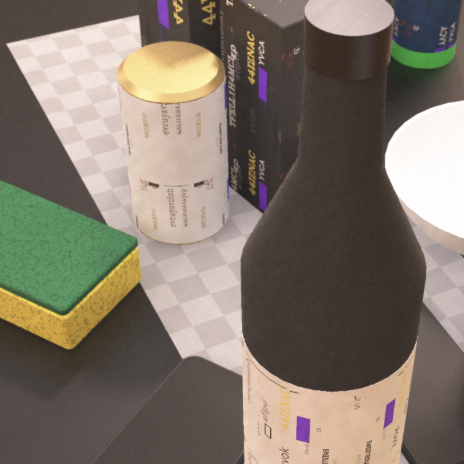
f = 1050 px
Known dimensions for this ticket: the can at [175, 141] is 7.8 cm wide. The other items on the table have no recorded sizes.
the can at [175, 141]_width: 7.8 cm
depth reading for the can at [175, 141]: 78.4 cm
